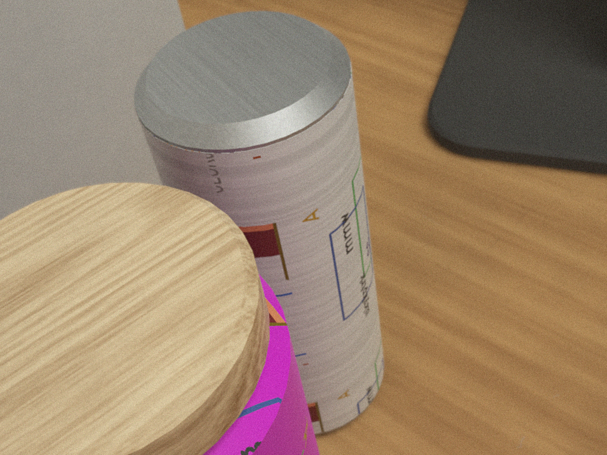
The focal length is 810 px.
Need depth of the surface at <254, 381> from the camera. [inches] 5.2in.
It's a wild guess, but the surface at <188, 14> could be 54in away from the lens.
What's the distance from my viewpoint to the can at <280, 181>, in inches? 7.3in.
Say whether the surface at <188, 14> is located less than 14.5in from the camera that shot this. No.
